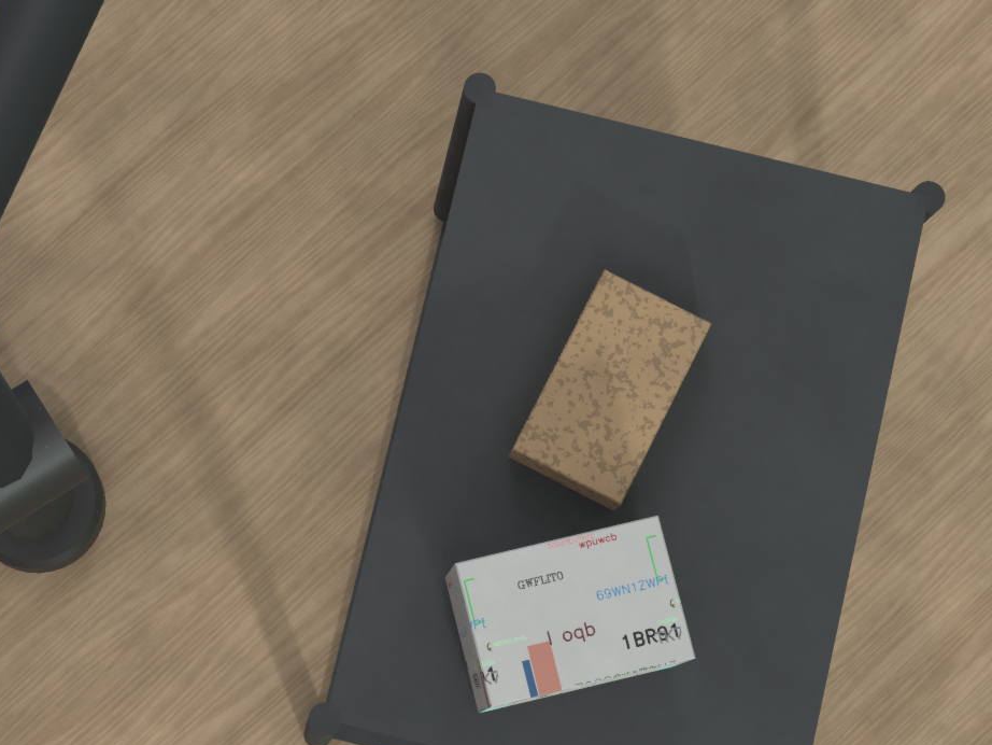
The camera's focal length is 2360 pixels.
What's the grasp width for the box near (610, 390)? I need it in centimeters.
Around 6 centimetres across.

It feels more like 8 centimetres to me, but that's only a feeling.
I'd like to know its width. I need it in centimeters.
My estimate is 6 centimetres.

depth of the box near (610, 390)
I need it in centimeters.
The camera is 120 centimetres from the box near (610, 390).

